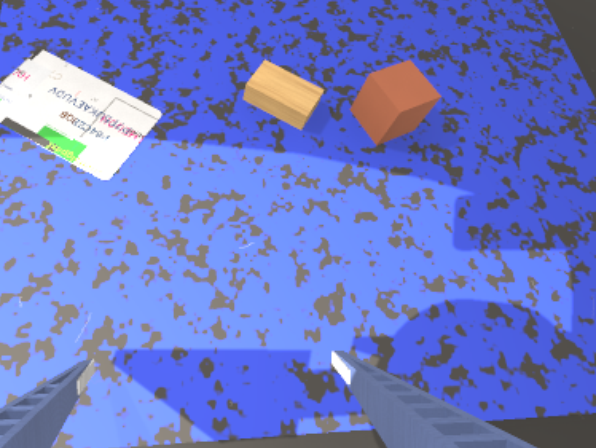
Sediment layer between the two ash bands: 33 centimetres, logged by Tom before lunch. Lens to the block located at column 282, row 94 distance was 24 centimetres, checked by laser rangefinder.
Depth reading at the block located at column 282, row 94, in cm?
24 centimetres
